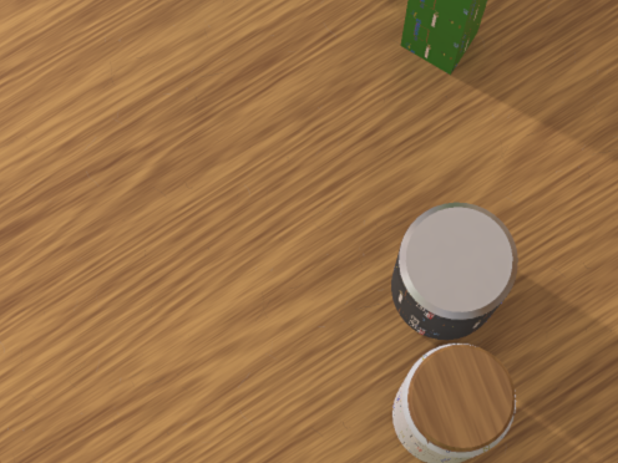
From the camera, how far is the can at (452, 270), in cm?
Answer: 88 cm.
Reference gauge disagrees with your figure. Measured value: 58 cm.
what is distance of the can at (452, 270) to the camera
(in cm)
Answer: 58 cm.
